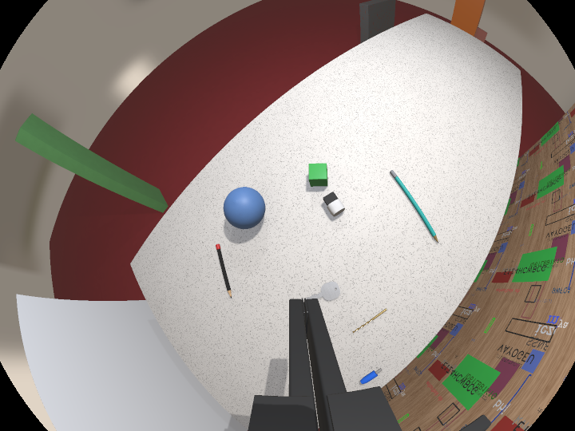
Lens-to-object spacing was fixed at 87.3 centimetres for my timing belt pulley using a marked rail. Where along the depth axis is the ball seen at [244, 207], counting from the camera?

Around 27.8 centimetres.

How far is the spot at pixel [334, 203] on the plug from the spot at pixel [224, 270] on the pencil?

That's roughly 21 centimetres.

